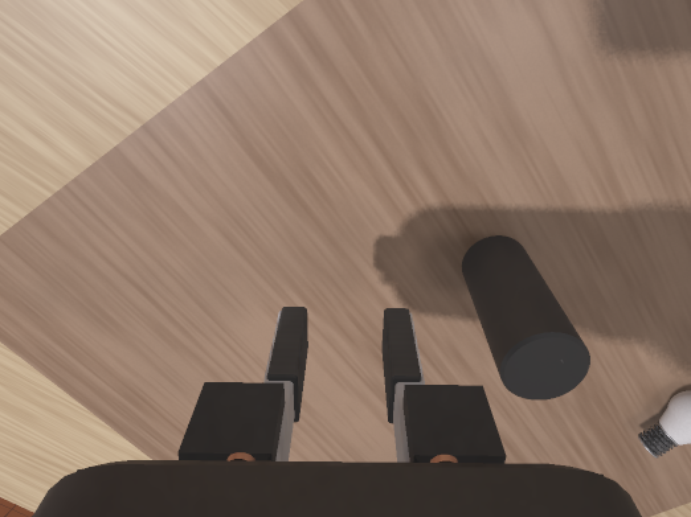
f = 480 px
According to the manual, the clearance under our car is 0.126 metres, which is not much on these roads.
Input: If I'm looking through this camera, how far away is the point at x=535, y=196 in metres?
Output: 0.175 metres
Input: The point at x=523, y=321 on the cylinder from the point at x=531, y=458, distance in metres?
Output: 0.141 metres
